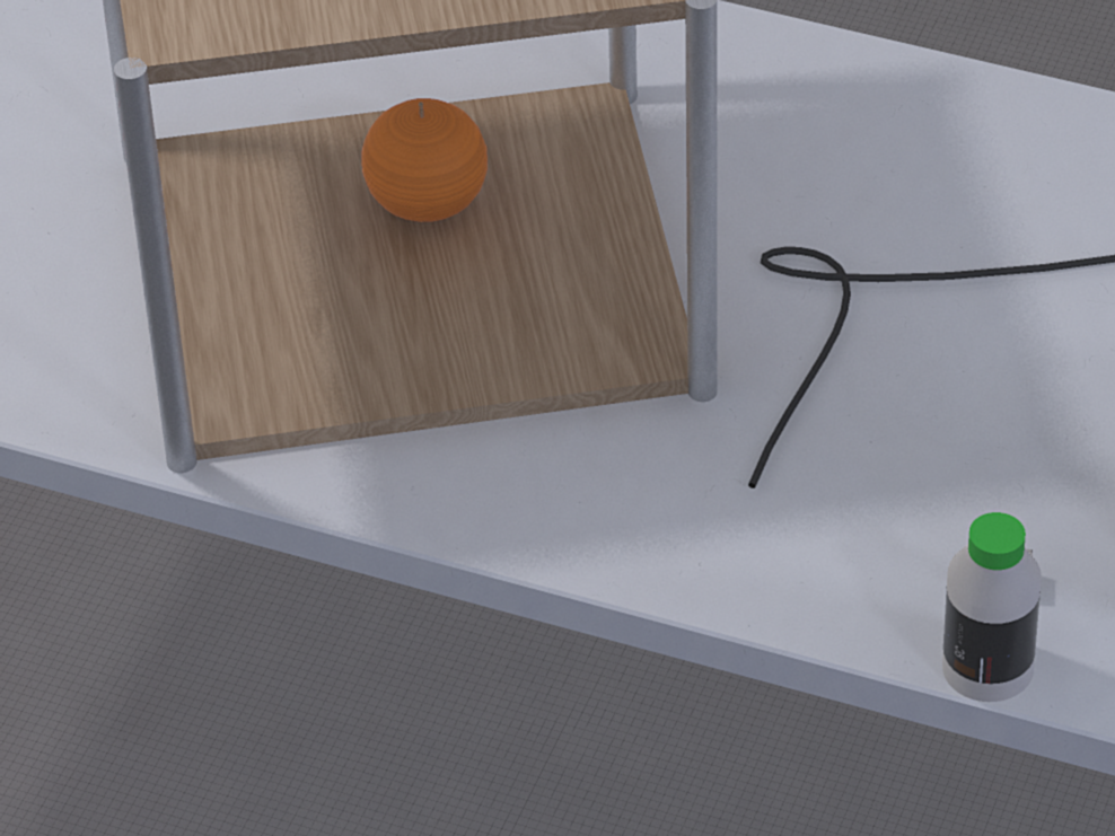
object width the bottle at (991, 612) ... 5 cm
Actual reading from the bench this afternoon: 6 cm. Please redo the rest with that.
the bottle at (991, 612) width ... 6 cm
